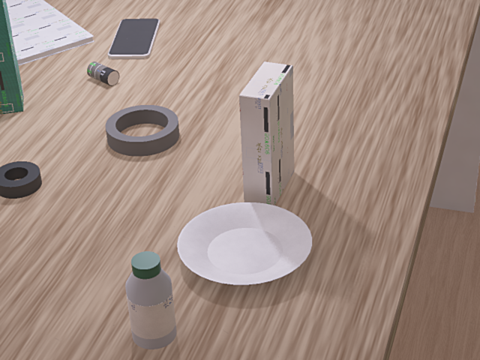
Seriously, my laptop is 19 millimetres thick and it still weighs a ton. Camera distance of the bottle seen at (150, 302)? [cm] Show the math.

Actual span ≈ 4.7 cm
Edge pixels: (127, 302), (172, 297)
Span in pixels = √((172 - 127)² + (302 - 297)²) = 45 px
Focal length ≈ 970 px
Distance = focal length · actual span / span in pixels = 970 · 4.7 / 45 = 101.3 cm
